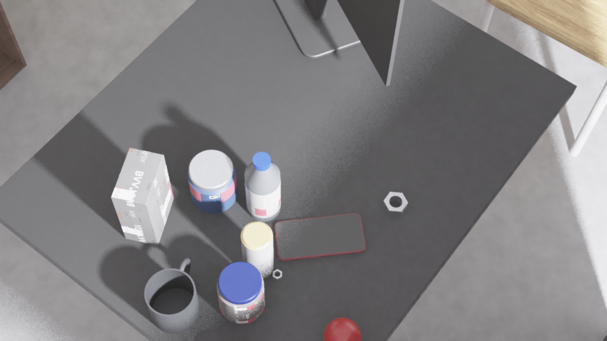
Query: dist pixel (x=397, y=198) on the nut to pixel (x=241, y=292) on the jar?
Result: 0.37 m
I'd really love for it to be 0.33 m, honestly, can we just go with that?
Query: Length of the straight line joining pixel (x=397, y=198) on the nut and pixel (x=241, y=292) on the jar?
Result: 0.37 m
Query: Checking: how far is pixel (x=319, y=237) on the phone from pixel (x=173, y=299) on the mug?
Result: 0.28 m
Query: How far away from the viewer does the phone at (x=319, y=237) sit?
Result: 1.69 m
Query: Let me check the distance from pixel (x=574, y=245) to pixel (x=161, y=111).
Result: 1.36 m
